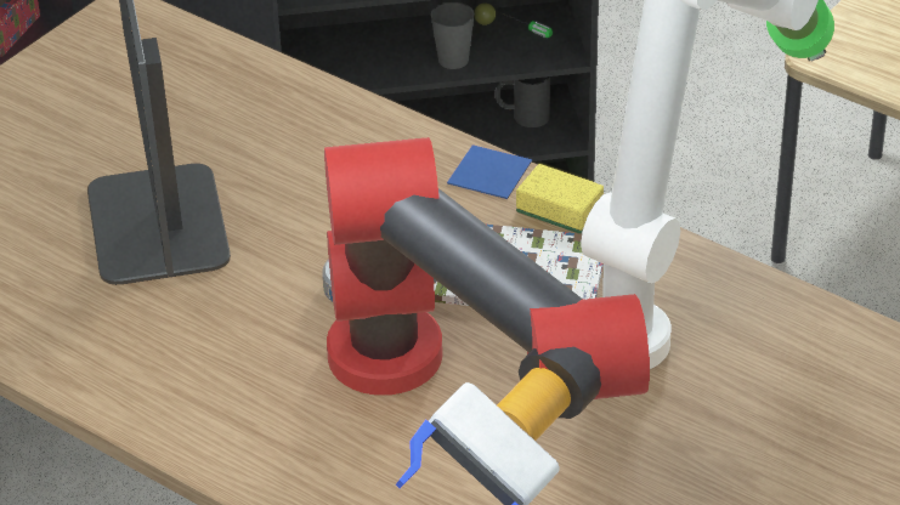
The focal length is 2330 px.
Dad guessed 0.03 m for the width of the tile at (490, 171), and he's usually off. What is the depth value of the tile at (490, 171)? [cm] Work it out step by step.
Physical span ≈ 8.7 cm
Edges: (459, 164), (519, 179)
Apparent span = √((519 - 459)² + (179 - 164)²) = 62 px
Distance = focal length · physical span / apparent span = 2330 · 8.7 / 62 = 327.0 cm
